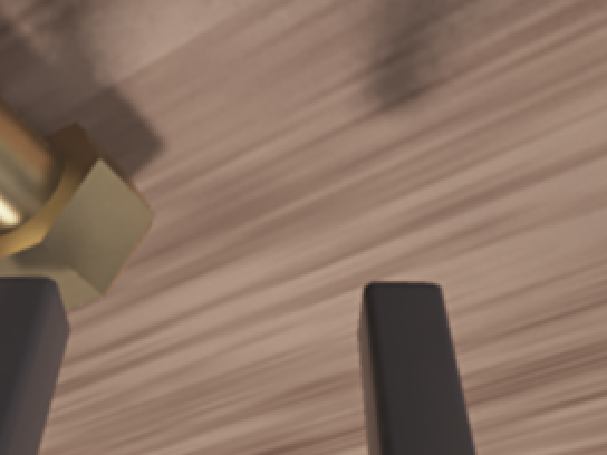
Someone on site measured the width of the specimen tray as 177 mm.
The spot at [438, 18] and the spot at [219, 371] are 120 mm apart.
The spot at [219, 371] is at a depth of 206 mm.
